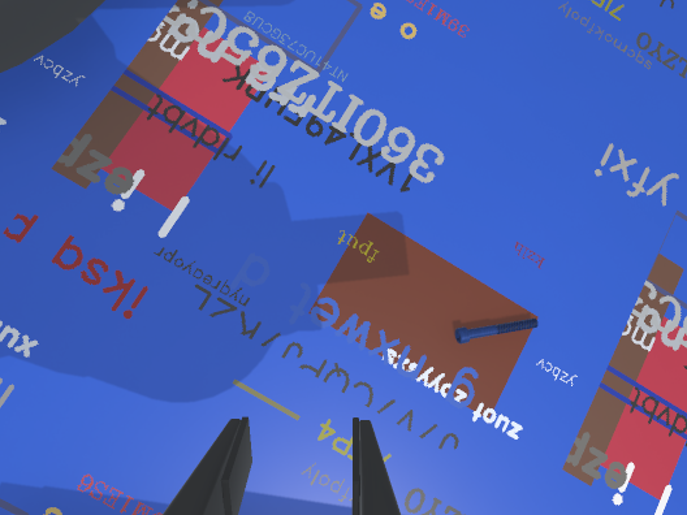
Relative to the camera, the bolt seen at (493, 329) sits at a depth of 13.7 cm.
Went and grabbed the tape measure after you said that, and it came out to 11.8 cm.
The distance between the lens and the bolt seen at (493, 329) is 11.8 cm.
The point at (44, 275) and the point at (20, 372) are 2.2 cm apart.
